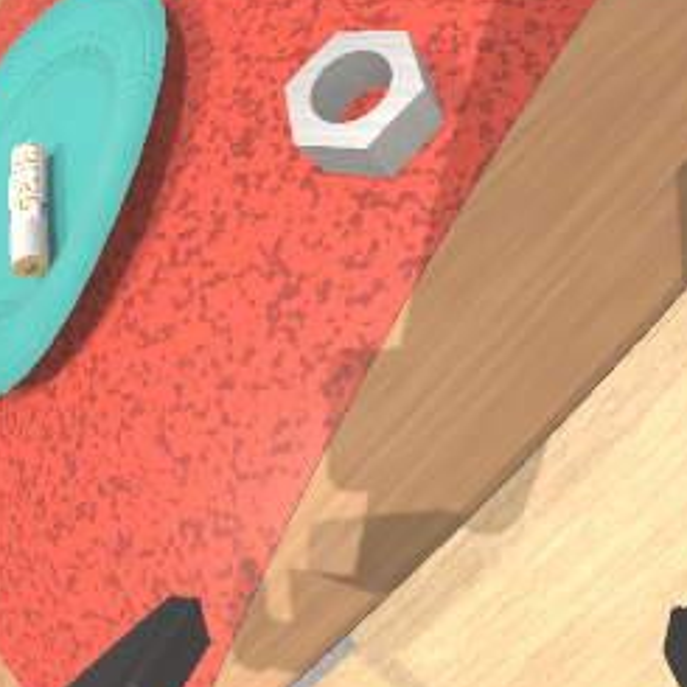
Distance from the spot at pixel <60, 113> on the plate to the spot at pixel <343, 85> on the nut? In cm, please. about 13.7 centimetres
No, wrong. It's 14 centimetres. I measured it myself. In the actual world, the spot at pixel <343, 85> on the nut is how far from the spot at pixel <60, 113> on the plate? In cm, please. 14 centimetres
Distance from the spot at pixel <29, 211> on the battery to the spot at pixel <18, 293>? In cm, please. about 3.6 centimetres
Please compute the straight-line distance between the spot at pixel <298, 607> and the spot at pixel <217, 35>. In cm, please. about 17.9 centimetres
